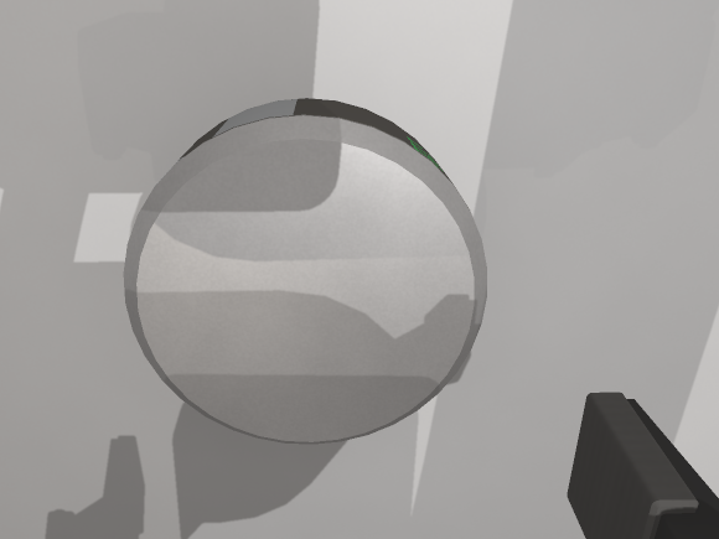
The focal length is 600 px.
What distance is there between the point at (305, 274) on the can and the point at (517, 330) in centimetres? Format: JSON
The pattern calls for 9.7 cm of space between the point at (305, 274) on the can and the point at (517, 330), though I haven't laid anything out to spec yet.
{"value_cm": 8}

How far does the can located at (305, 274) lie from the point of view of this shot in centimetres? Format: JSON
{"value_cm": 13.5}

